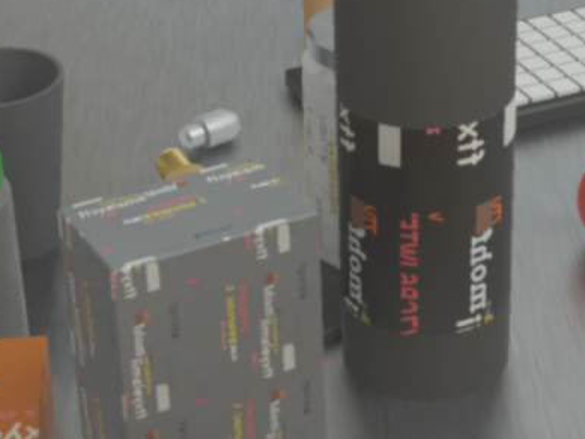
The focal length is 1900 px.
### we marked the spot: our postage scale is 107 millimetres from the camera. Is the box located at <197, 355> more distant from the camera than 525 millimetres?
Yes

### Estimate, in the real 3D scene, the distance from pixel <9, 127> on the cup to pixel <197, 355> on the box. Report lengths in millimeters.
275 millimetres

